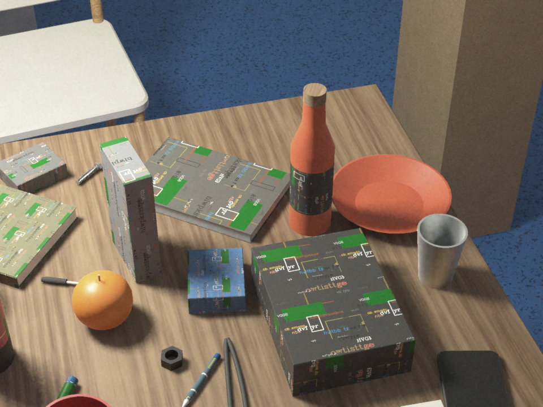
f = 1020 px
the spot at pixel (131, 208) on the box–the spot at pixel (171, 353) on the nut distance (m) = 0.19
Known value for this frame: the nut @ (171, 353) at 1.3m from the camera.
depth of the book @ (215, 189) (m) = 1.53
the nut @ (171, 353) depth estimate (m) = 1.3
